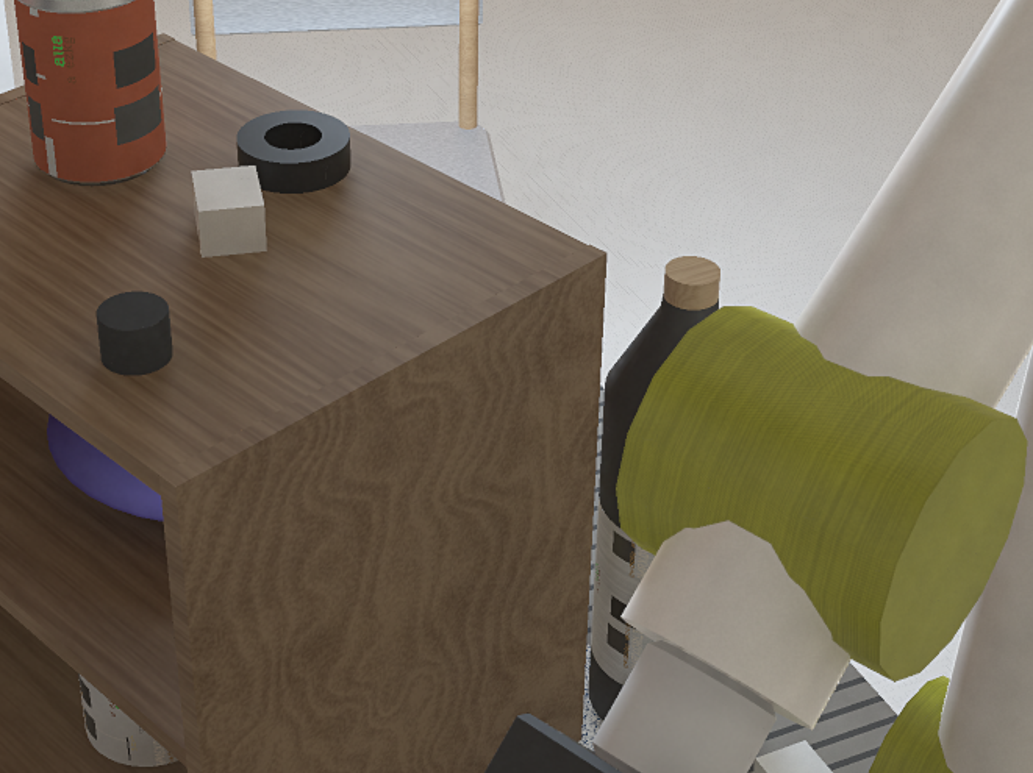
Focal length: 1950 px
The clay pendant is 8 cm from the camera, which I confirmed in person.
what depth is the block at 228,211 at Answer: About 99.4 cm.
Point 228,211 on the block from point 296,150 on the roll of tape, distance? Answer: About 8.3 cm.
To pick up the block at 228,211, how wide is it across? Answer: About 3.4 cm.
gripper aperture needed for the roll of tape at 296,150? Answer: About 6 cm.
